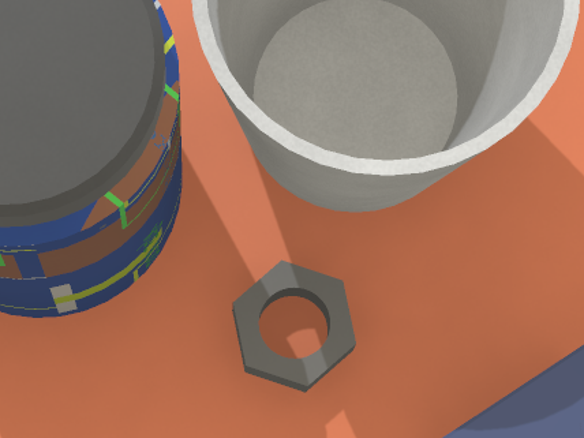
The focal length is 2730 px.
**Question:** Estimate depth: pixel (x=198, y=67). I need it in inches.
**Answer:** Estimated at 25.4 inches.

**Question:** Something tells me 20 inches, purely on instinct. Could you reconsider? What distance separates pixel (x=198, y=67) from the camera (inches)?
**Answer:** 25.4 inches from the camera.

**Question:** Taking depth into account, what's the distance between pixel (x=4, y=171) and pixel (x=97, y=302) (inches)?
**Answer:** Looks like 4.6 inches.

